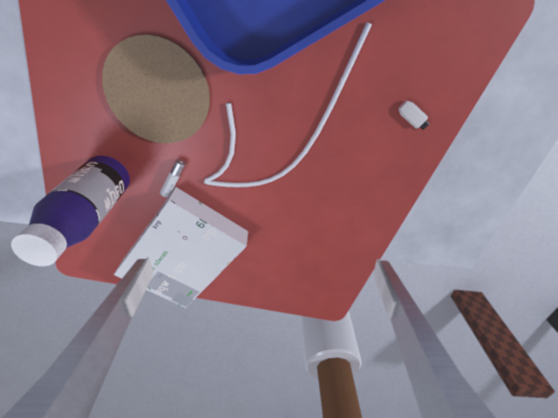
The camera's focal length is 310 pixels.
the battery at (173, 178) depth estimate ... 0.317 m
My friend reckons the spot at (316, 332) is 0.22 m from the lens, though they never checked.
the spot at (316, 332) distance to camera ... 0.507 m
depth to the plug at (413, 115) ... 0.29 m
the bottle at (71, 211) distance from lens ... 0.244 m
